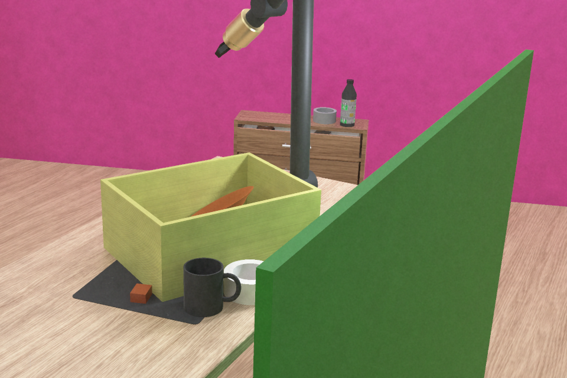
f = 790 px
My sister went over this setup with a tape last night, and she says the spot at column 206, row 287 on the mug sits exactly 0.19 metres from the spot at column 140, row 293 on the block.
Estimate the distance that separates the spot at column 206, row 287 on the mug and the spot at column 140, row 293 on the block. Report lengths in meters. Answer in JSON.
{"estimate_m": 0.19}

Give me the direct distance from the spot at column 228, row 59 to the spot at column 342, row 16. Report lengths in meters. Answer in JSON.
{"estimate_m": 0.83}

